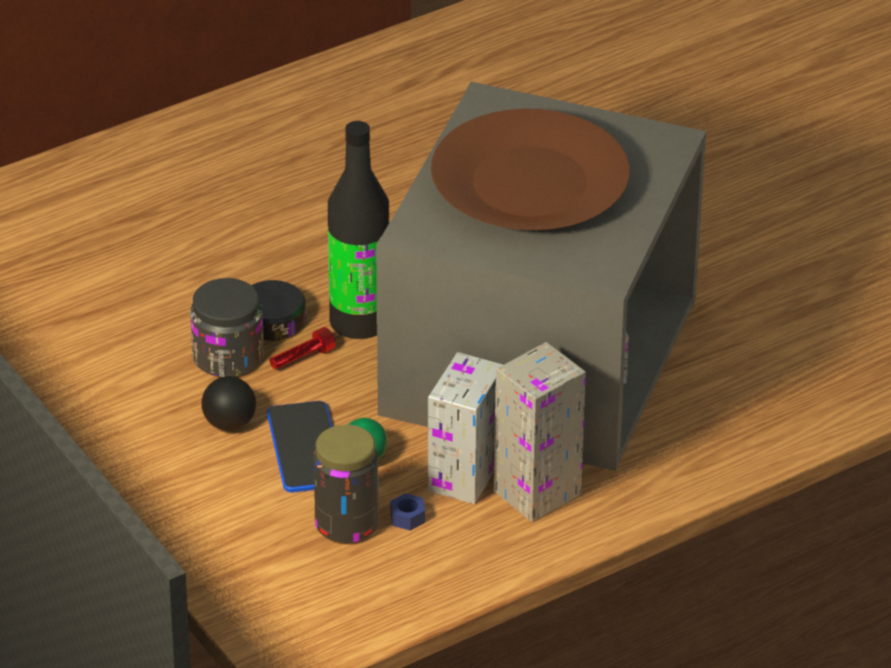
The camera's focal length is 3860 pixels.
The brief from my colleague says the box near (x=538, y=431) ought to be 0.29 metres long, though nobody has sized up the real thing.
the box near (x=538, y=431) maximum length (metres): 0.21
